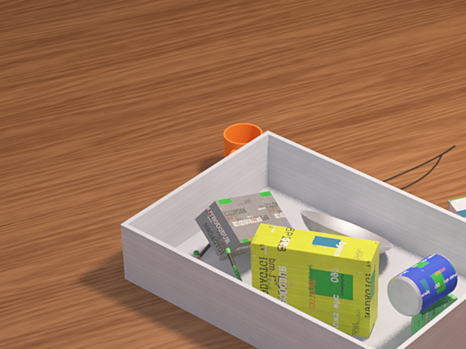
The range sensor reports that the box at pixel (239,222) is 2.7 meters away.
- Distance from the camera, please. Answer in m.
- 2.7 meters
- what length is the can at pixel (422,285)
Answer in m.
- 0.1 meters
